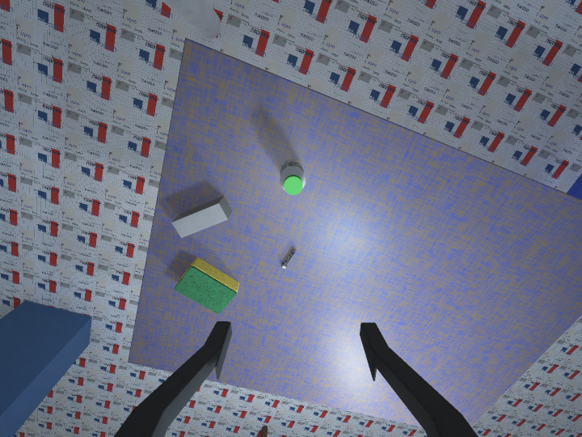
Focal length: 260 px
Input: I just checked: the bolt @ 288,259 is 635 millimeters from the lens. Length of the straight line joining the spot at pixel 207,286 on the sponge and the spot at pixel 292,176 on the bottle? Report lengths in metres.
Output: 0.348 metres
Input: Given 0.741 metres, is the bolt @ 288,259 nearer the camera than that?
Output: yes
